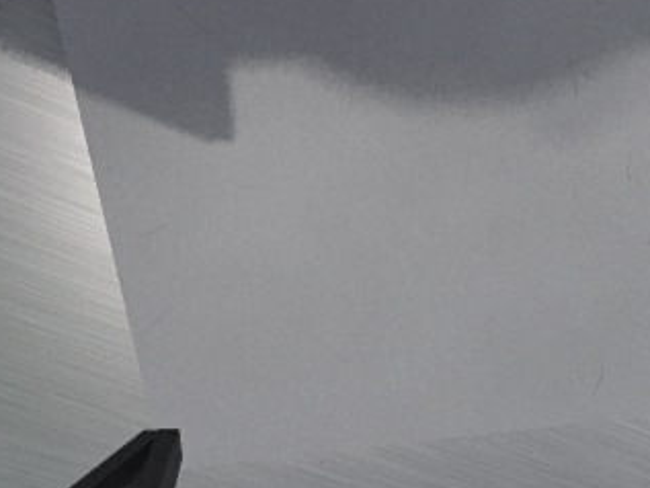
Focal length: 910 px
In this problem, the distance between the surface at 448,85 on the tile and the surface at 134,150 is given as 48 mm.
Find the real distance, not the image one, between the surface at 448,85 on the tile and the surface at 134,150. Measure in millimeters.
48 mm
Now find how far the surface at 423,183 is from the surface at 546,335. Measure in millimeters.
~37 mm
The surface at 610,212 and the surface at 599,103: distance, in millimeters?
~19 mm
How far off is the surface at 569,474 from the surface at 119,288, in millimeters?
~90 mm
